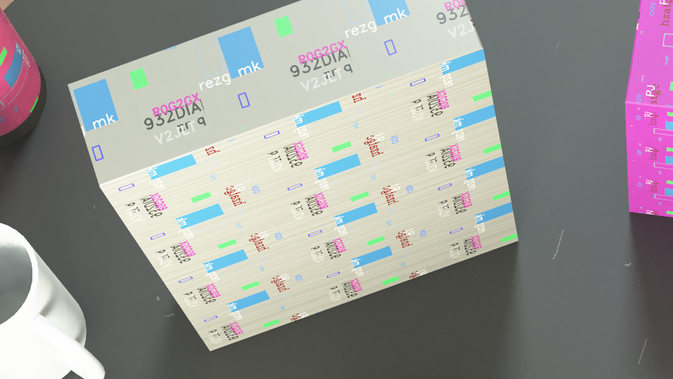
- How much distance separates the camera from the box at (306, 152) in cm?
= 110.6
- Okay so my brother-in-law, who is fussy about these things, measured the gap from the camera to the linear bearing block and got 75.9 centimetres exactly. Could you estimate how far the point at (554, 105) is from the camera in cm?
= 134.9
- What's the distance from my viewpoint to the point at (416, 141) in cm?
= 113.9
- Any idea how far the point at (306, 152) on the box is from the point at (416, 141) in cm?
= 6.3
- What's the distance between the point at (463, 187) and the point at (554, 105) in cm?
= 15.3
